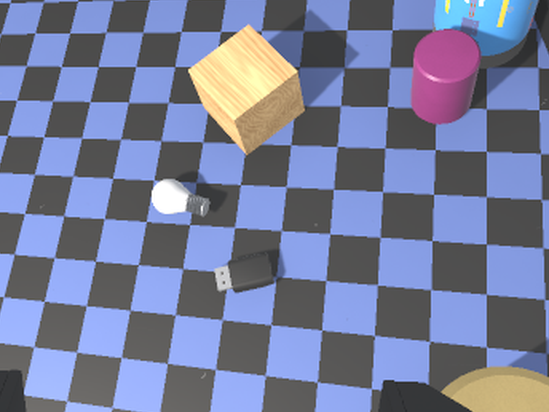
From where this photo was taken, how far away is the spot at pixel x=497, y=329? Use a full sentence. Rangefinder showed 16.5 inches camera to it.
Seen from the camera, the spot at pixel x=497, y=329 lies at a depth of 16.5 inches.
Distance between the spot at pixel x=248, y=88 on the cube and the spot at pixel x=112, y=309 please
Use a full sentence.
A straight line from the spot at pixel x=248, y=88 on the cube to the spot at pixel x=112, y=309 would be 6.4 inches long.
